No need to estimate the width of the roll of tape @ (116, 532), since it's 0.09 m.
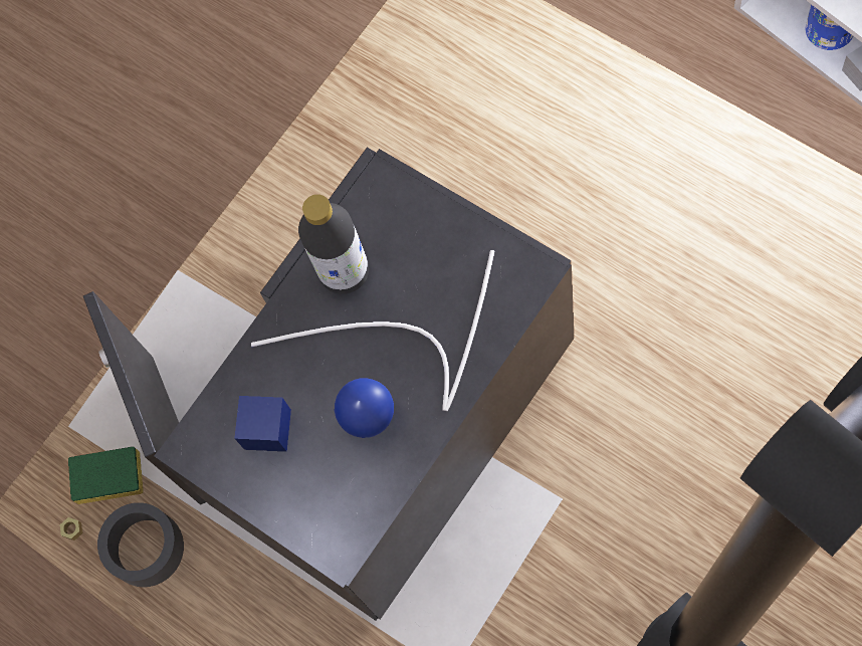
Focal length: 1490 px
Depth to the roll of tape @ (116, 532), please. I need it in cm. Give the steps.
Physical size ≈ 9.0 cm (given)
Edge pixels: (104, 521), (176, 569)
Size in the image = √((176 − 104)² + (569 − 521)²) = 87 px
Depth = focal length × physical size / size in the image = 1490 × 9.0 / 87 = 154.1 cm
